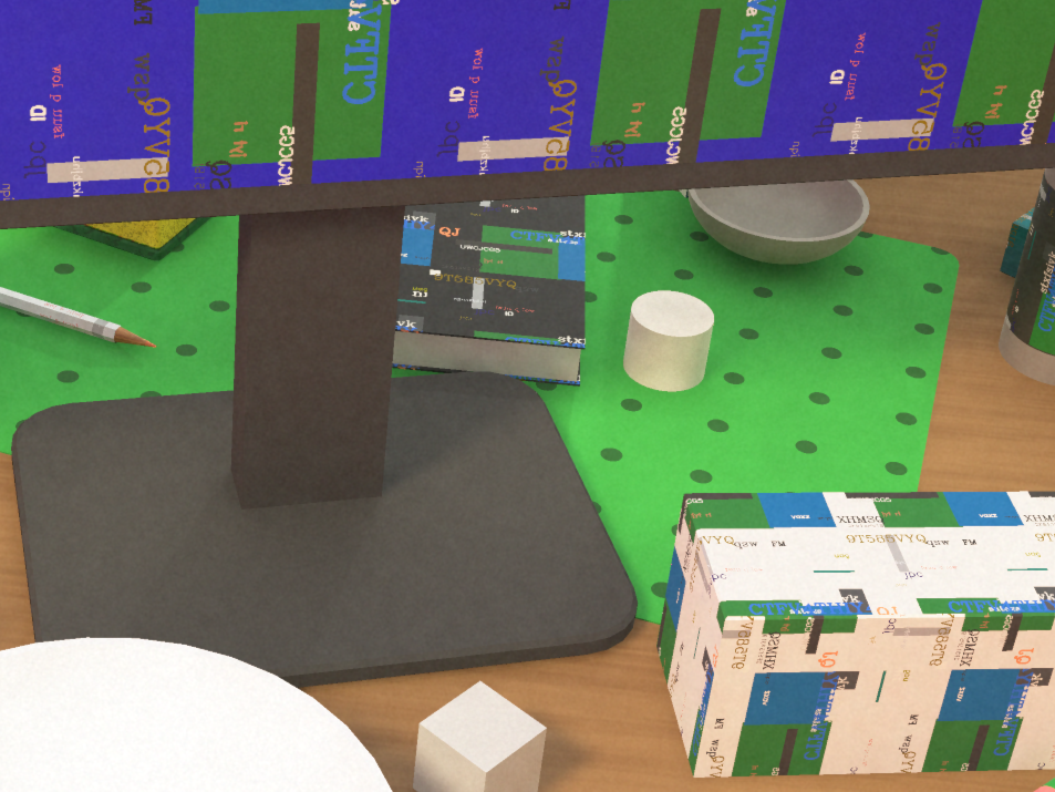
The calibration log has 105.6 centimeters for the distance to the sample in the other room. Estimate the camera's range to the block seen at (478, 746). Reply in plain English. That's 68.1 centimeters.
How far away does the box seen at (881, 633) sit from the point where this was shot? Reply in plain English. Its depth is about 68.9 centimeters.
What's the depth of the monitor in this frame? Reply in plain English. 70.4 centimeters, roughly.
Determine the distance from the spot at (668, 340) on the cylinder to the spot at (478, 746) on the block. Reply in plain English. About 26.3 centimeters.
